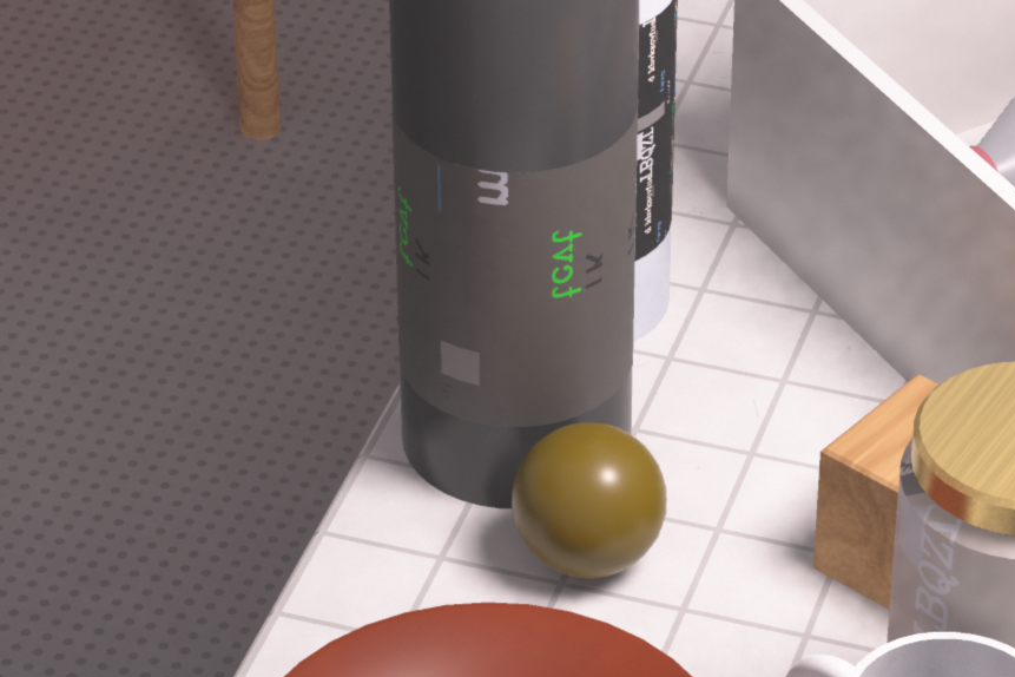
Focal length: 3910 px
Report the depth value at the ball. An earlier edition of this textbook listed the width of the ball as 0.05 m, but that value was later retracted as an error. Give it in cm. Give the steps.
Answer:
Actual size ≈ 5.5 cm
Endpoints: (513, 500), (666, 500)
Size in the image = 666 - 513 = 153 px
Distance = focal length × actual size / size in the image = 3910 × 5.5 / 153 = 140.6 cm
